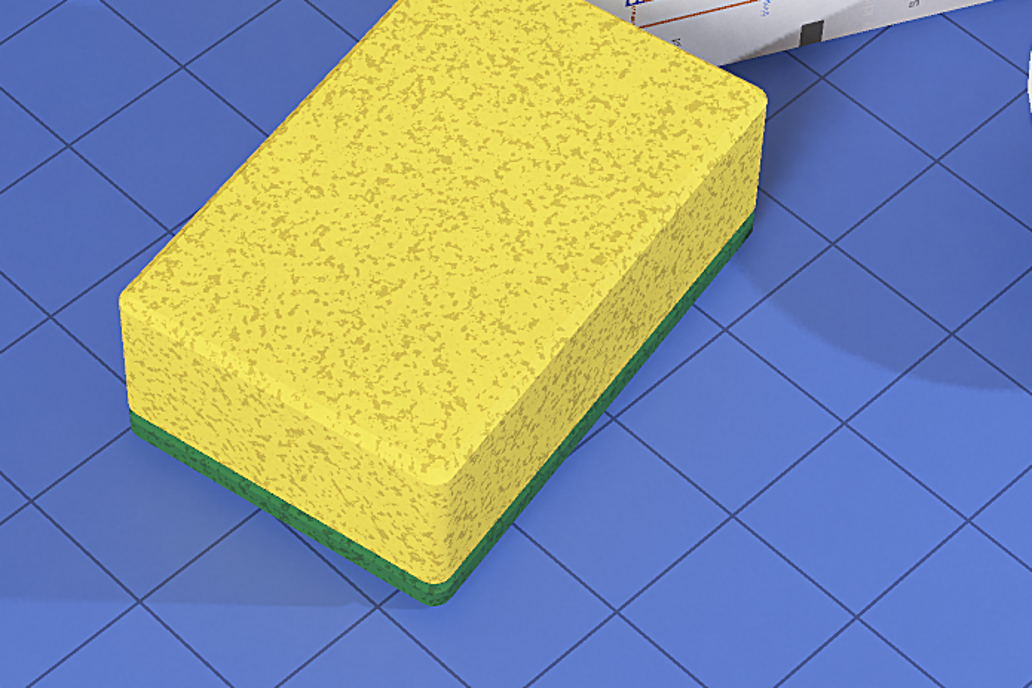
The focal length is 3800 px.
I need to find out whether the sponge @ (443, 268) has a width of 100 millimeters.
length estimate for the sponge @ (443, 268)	112 millimeters
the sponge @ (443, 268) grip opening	78 millimeters
